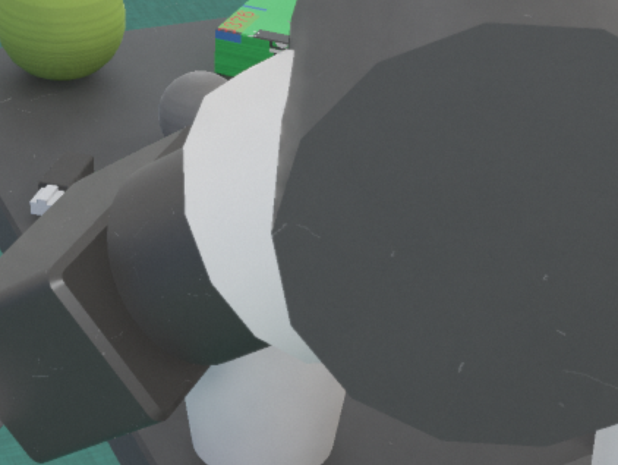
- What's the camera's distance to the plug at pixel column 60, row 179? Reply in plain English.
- I'd say 36.7 in.
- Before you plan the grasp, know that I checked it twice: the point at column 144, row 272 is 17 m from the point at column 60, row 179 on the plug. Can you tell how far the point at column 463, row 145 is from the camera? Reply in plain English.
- The point at column 463, row 145 sits about 15.9 in away.
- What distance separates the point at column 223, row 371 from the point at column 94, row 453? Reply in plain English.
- ~61 in
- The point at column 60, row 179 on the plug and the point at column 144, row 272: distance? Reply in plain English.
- That 17 m doesn't fit this picture. I'd estimate 17 in.
